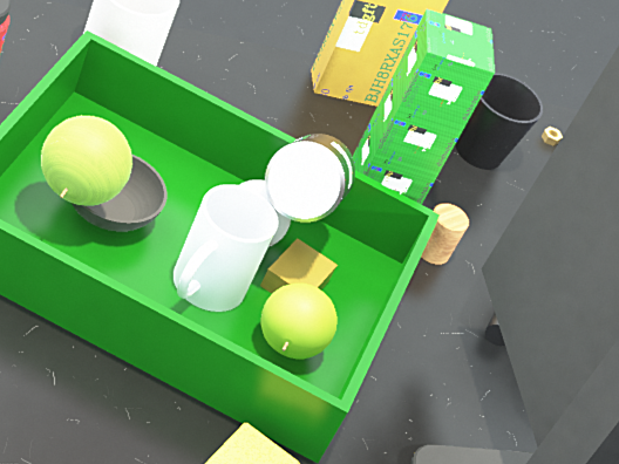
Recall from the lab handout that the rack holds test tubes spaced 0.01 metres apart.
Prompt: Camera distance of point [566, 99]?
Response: It's about 3.58 metres away.

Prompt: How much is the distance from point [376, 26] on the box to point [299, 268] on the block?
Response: My estimate is 0.33 metres.

